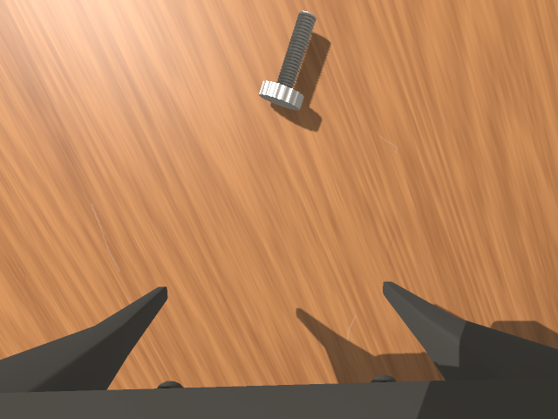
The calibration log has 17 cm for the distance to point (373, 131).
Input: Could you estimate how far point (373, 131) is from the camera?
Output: 17 cm
